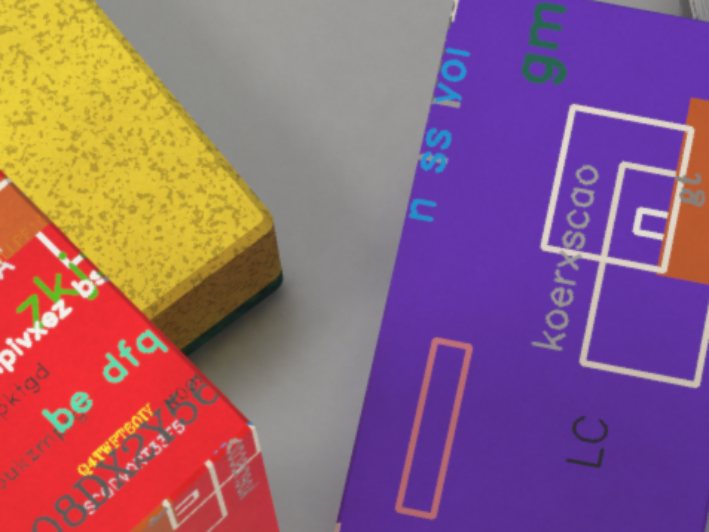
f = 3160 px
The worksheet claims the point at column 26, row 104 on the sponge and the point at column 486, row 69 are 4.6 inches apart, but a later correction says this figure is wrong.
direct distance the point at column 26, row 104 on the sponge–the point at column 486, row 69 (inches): 4
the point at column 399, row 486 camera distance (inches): 23.5
